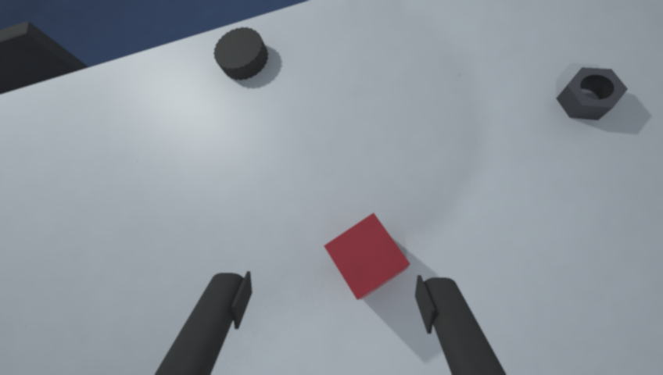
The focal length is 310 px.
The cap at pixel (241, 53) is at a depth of 291 mm.
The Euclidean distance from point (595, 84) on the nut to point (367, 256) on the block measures 214 mm.
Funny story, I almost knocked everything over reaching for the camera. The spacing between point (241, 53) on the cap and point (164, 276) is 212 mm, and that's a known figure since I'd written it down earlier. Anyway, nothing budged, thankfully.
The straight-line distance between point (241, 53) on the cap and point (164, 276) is 212 mm.
